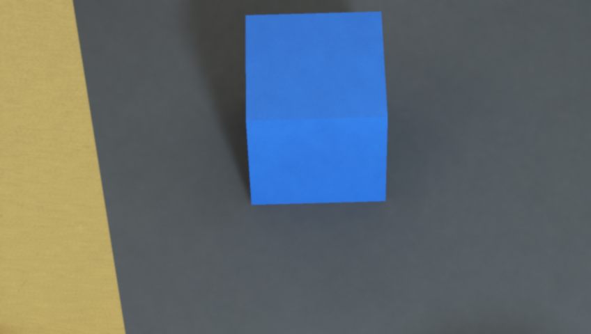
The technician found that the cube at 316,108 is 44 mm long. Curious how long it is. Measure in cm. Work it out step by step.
True size ≈ 4.4 cm (your figure)
Answer: 4.4 cm
